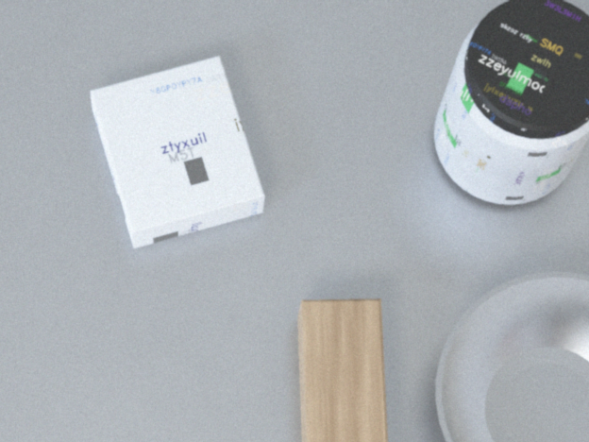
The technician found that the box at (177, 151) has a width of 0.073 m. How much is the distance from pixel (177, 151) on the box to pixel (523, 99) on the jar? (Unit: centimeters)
18.8 cm
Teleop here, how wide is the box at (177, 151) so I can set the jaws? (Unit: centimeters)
7.3 cm
